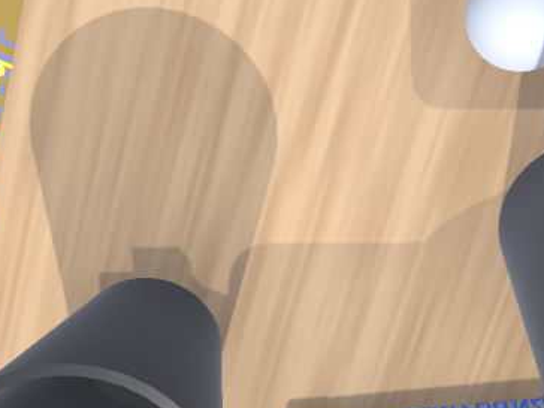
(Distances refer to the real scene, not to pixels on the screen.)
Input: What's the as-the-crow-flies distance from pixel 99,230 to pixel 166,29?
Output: 69 millimetres.
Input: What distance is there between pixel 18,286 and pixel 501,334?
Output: 161 millimetres.
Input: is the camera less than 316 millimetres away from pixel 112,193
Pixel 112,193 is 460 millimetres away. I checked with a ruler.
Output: No.
